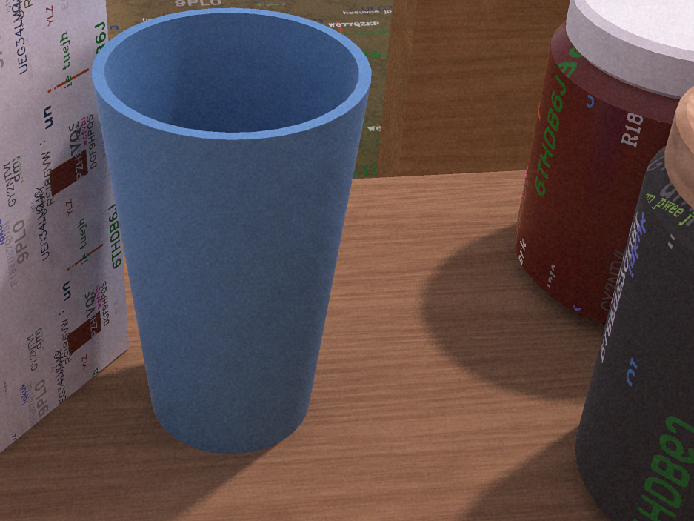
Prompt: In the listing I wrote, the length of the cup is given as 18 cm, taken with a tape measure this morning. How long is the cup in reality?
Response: 18 cm.

